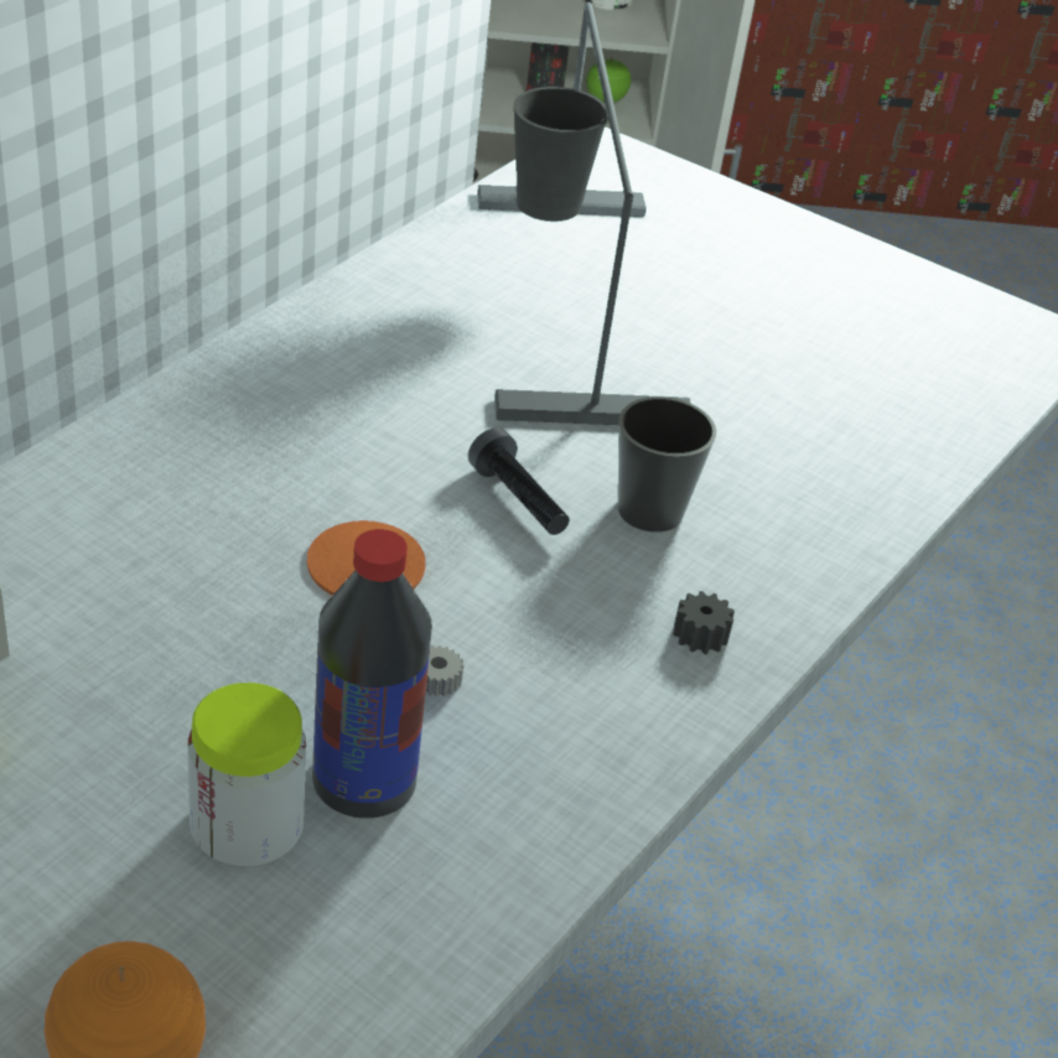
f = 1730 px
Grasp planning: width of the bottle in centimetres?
Measured across, the bottle comes to 6.5 centimeters.
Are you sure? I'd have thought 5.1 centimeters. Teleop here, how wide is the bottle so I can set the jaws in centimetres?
In reality, the bottle is 6.5 centimeters wide.
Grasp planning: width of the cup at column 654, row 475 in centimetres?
The width across the cup at column 654, row 475 works out to 6.2 centimeters.
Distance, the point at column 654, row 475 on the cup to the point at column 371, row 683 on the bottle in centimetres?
As the crow flies, the point at column 654, row 475 on the cup to the point at column 371, row 683 on the bottle is 35.2 centimeters.
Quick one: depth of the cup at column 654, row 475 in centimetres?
Relative to the camera, the cup at column 654, row 475 sits at a depth of 125.6 centimeters.
